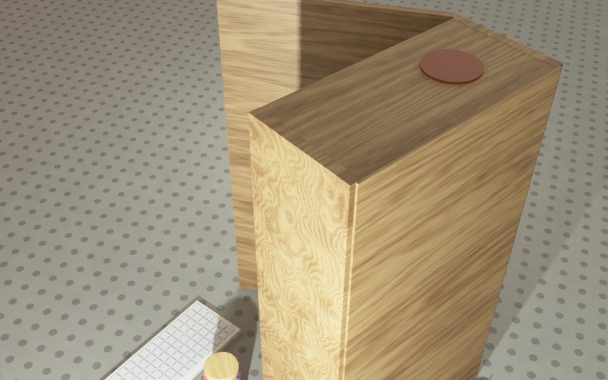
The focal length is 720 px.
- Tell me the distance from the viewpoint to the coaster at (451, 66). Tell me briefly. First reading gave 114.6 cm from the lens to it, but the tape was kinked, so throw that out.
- 95.9 cm.
